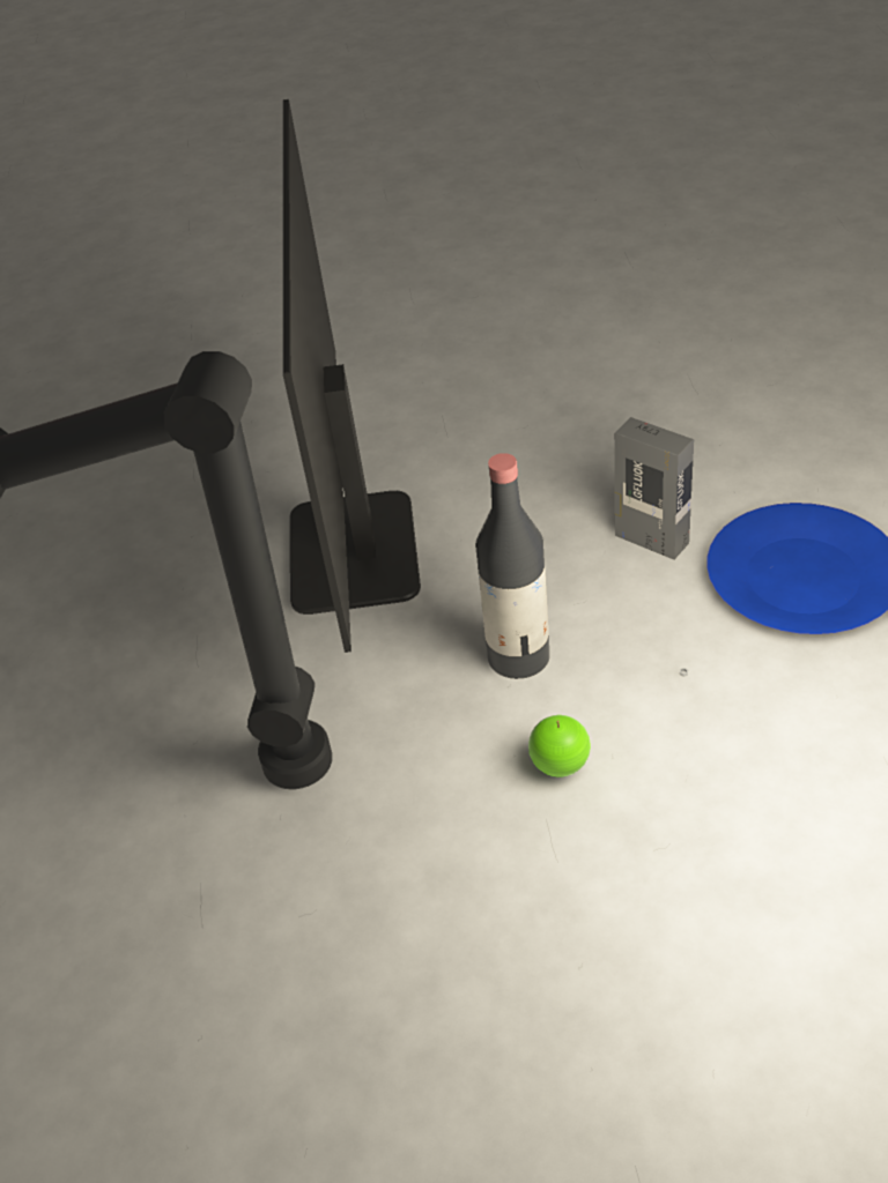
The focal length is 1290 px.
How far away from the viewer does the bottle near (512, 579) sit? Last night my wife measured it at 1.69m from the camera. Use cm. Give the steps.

Distance ≈ 169.0 cm (as stated)
So the depth is 169.0 cm.
